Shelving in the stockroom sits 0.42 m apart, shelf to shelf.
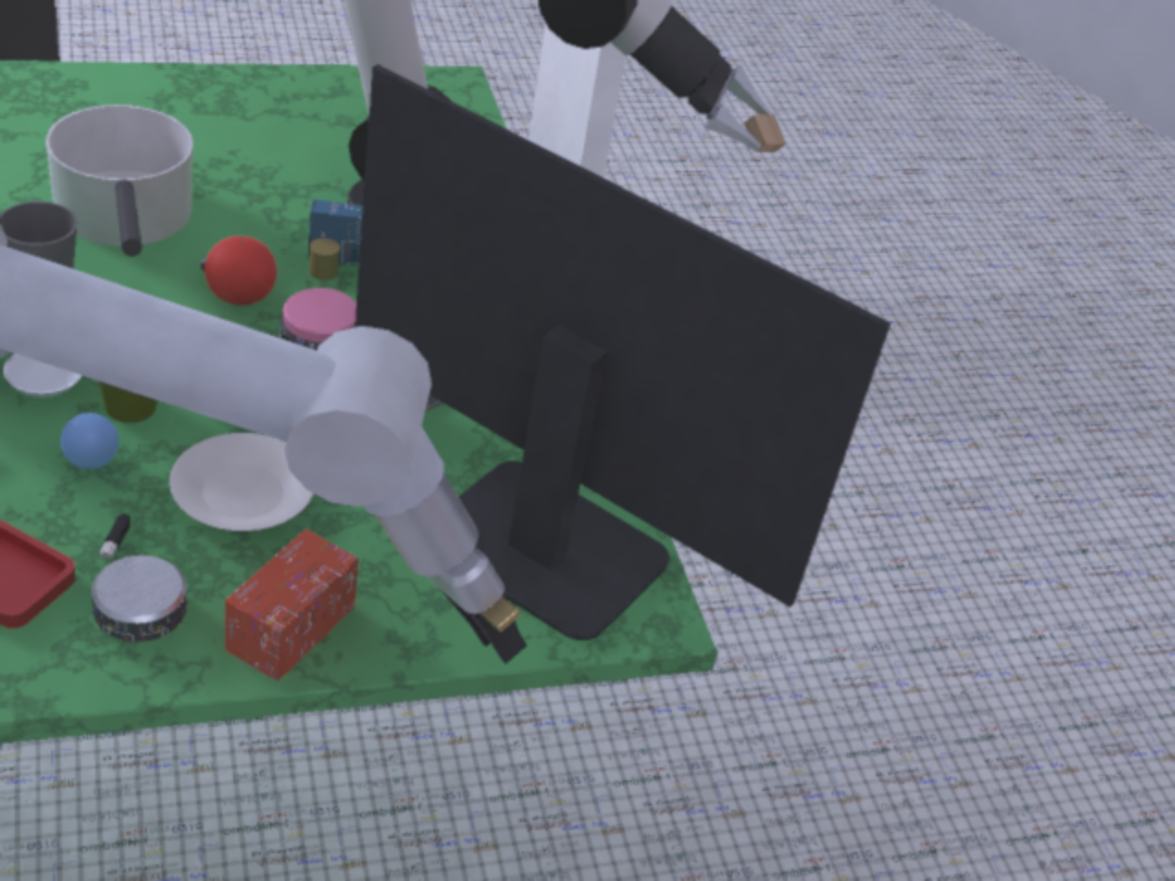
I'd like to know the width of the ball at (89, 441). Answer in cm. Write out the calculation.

Depth ≈ 159.6 cm
Edges: (70, 421), (109, 460)
Size in the image = sqrt((109 - 70)^2 + (460 - 421)^2) = 55 px
Focal length ≈ 1590 px
True size = depth * size in the image / focal length = 159.6 * 55 / 1590 = 5.5 cm
